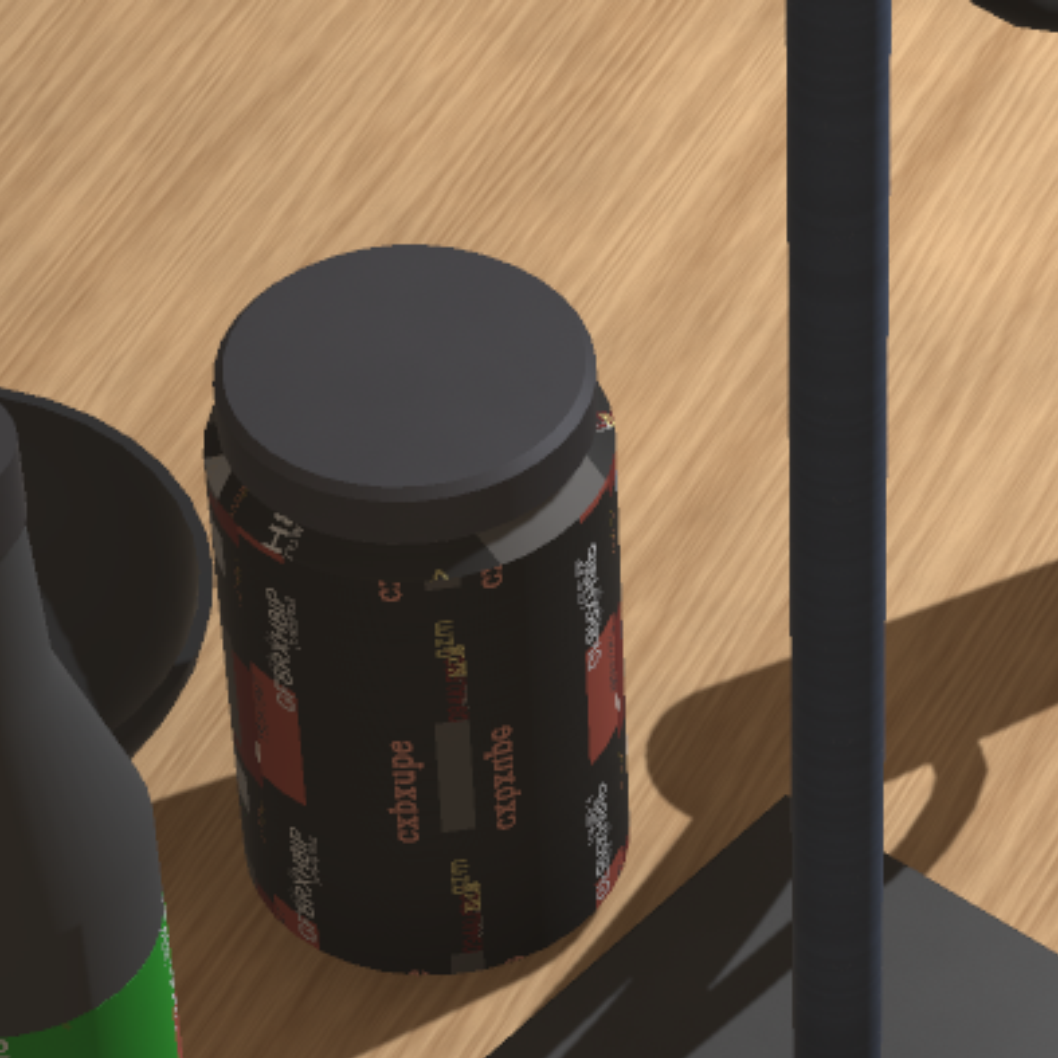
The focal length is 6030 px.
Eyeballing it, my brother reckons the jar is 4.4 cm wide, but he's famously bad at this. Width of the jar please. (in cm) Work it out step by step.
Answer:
Distance ≈ 119.1 cm
Edges: (221, 616), (621, 602)
Size in the image = √((621 − 221)² + (616 − 602)²) = 400 px
Physical size = distance × size in the image ÷ focal length = 119.1 × 400 ÷ 6030 = 7.9 cm
